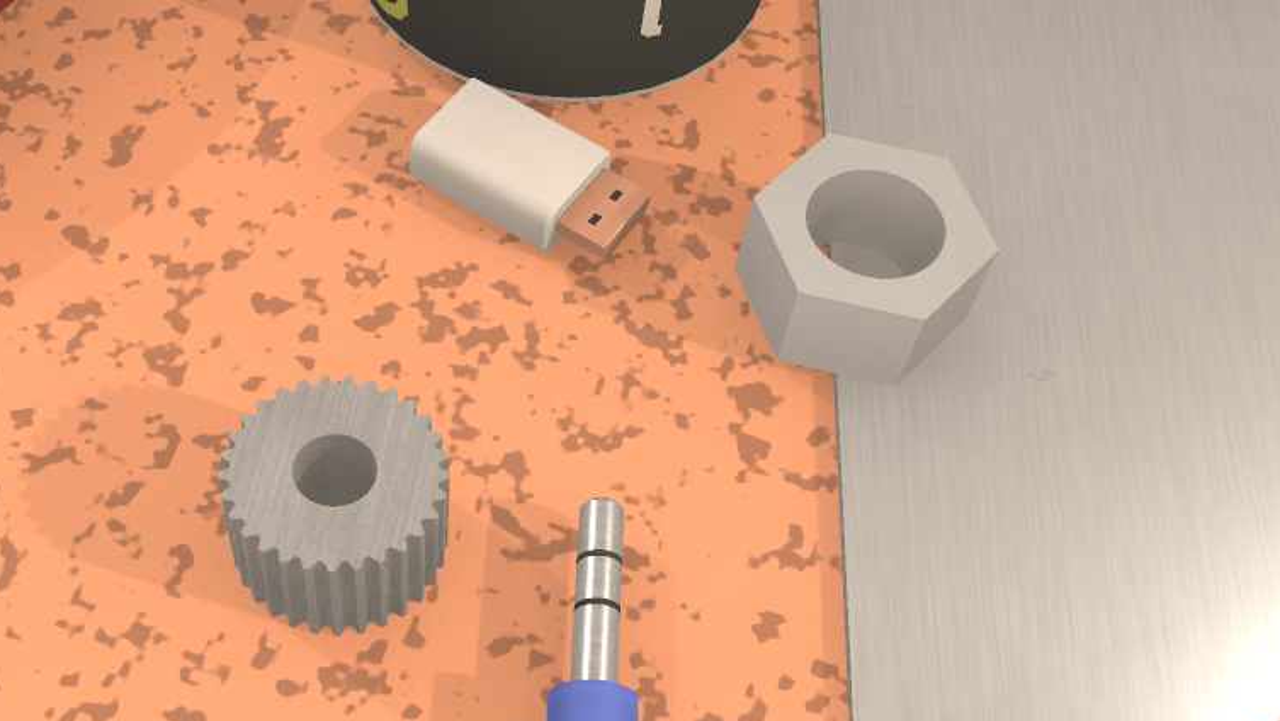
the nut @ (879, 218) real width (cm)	3.5
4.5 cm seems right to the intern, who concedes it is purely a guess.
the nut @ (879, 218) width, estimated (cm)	3.5
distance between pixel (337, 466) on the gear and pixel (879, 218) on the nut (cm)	9.6
